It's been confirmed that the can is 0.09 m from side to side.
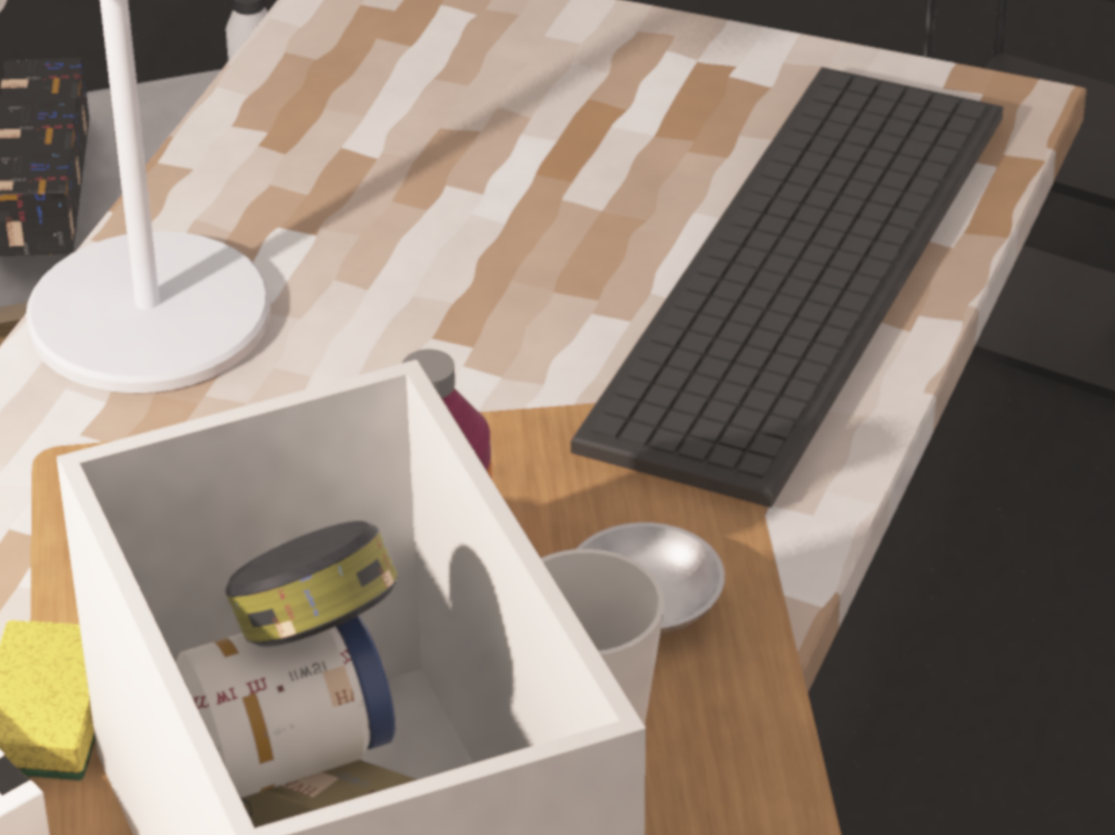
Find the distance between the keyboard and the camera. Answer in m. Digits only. 2.33
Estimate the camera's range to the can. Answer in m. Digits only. 1.84
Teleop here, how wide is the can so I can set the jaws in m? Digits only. 0.09
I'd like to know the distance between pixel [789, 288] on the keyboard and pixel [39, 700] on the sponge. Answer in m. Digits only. 0.62
